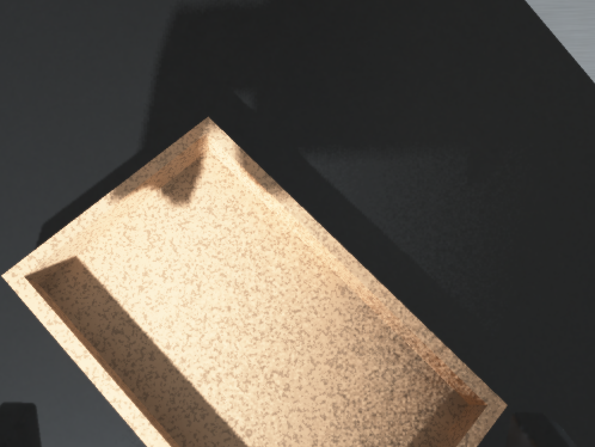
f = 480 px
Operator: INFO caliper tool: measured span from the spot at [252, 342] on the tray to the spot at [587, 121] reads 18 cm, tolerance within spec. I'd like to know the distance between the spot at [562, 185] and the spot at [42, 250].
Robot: 20.6 cm
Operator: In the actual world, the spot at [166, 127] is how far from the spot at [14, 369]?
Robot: 10.4 cm
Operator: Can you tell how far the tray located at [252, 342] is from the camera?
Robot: 16.9 cm
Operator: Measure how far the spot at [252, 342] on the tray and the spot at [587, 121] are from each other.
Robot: 18 cm
